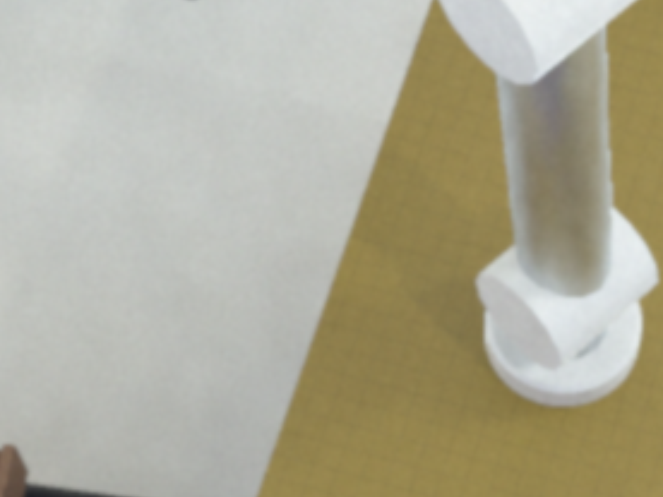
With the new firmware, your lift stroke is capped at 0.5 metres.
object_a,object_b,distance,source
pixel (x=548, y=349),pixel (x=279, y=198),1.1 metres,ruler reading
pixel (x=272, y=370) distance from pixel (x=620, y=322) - 0.9 metres.
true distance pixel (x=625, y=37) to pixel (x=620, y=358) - 0.3 metres.
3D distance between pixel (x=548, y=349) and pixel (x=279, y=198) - 1.1 metres.
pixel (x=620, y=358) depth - 1.7 metres.
